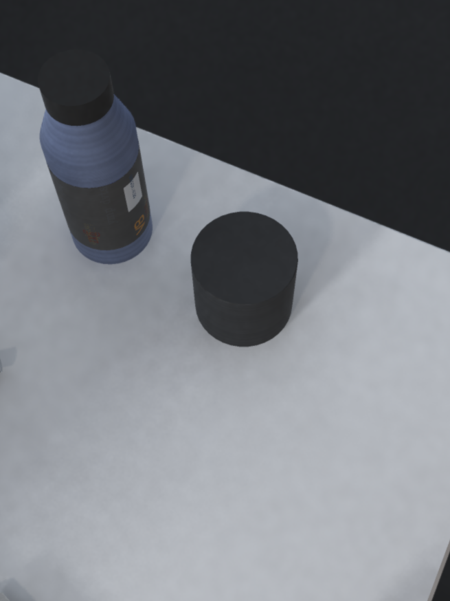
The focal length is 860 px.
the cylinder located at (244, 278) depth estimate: 40.1 cm.
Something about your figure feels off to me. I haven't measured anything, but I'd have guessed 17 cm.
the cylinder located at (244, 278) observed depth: 40.1 cm.
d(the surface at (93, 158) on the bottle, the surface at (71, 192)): 2.9 cm.
